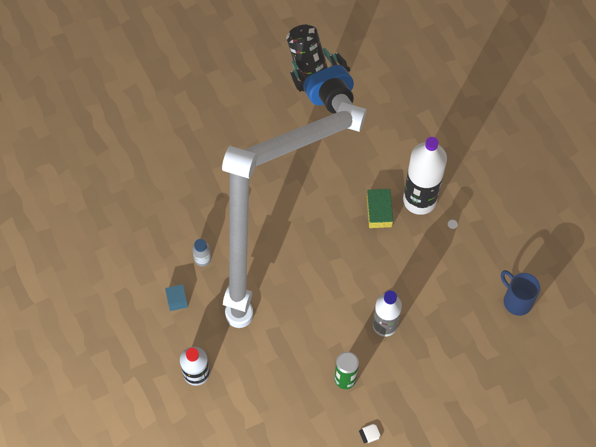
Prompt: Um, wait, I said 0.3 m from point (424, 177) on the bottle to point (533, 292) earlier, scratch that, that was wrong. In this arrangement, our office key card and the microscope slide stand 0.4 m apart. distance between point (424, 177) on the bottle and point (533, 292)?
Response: roughly 0.4 m

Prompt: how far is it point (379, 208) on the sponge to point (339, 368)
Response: 0.48 m or so.

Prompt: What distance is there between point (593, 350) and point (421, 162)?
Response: Approximately 0.63 m.

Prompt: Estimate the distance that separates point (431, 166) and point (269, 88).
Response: I'd say 0.6 m.

